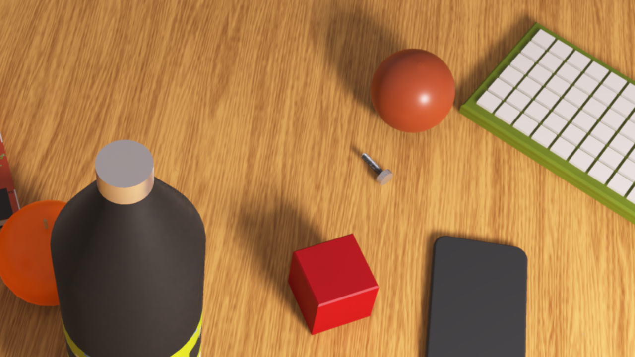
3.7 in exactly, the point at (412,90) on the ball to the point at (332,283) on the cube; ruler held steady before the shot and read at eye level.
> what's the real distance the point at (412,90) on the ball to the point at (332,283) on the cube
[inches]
3.7 in
